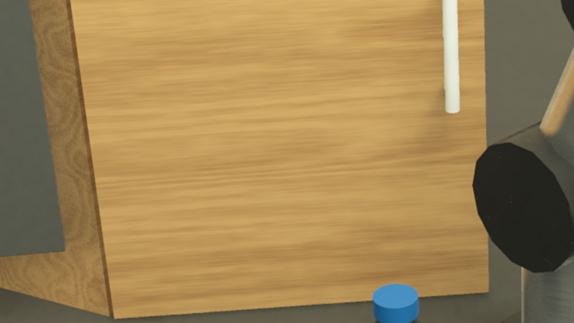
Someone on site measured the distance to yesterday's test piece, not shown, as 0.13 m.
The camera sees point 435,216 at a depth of 1.41 m.
